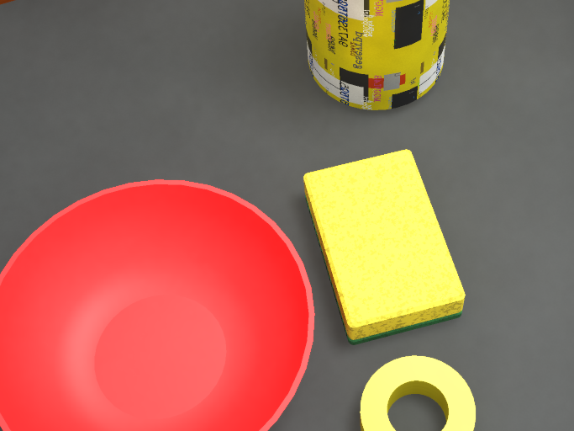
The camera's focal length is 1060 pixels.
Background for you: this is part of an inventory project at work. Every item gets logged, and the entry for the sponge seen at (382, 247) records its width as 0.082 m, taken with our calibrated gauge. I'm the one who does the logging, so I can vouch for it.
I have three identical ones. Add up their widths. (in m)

It works out to 0.246 m.

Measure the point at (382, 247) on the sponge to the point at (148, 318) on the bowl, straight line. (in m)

I get 0.166 m.

